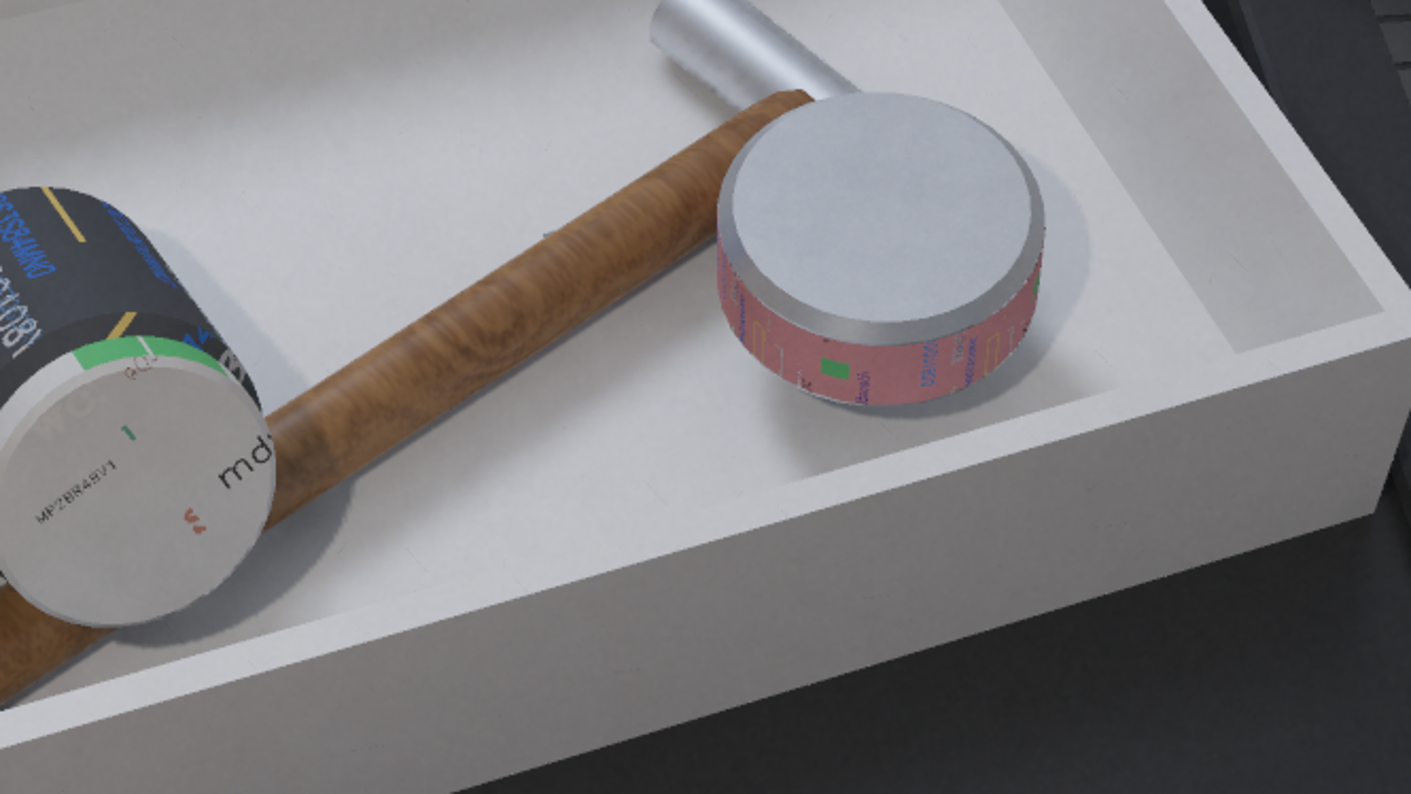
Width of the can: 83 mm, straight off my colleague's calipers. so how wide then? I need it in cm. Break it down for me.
Physical span = 8.3 cm (as stated)
There's nothing to calculate: the width is 8.3 cm.
